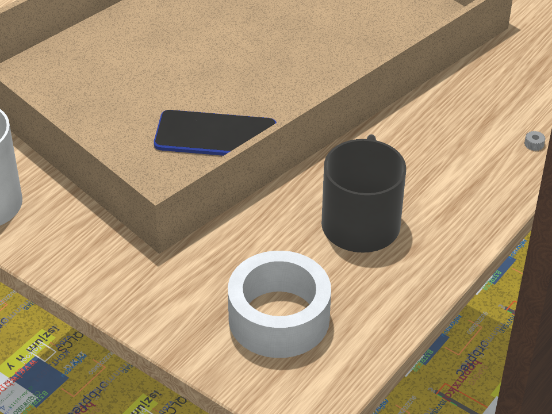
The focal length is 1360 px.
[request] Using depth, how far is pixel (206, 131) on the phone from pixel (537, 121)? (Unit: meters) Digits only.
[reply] 0.41
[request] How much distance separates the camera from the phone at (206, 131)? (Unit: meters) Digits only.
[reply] 1.63
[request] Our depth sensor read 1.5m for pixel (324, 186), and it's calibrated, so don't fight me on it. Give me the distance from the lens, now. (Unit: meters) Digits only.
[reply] 1.5
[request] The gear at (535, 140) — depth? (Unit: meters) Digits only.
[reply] 1.64
